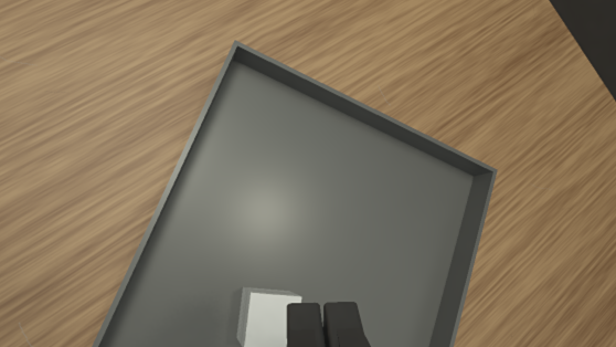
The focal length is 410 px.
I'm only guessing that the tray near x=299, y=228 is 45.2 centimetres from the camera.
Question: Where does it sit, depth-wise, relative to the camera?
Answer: 24.1 centimetres.

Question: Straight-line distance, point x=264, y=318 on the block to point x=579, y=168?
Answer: 26.5 centimetres.

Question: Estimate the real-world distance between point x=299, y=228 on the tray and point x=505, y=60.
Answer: 20.5 centimetres.

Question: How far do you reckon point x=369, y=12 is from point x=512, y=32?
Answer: 12 centimetres.

